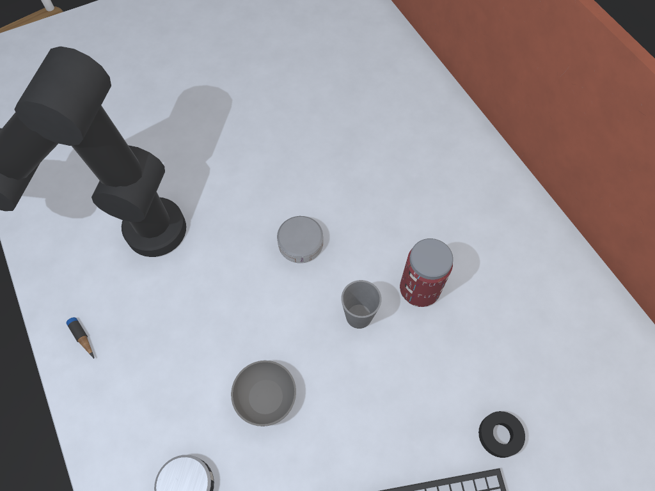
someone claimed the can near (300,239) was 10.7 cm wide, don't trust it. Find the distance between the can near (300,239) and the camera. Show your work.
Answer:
Physical size ≈ 8.3 cm
Endpoints: (277, 239), (322, 239)
Size in the image = 322 - 277 = 45 px
Focal length ≈ 570 px
Depth = focal length * physical size / size in the image = 570 * 8.3 / 45 = 105.1 cm
